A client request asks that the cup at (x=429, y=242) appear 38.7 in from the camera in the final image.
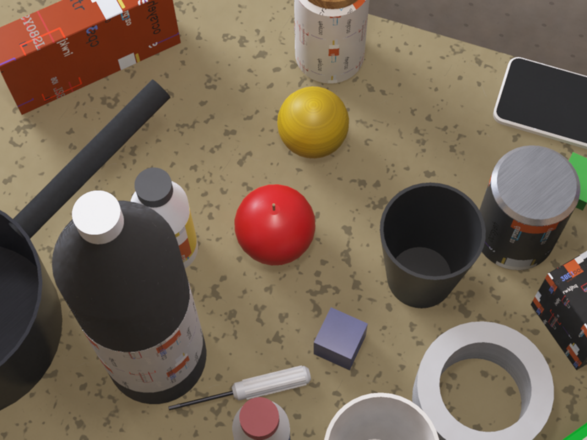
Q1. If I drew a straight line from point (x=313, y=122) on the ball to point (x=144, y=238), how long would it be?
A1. Roughly 12.1 in.

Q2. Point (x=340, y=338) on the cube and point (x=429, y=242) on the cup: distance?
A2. Roughly 5.1 in.

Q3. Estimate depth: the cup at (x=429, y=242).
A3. Roughly 39.9 in.

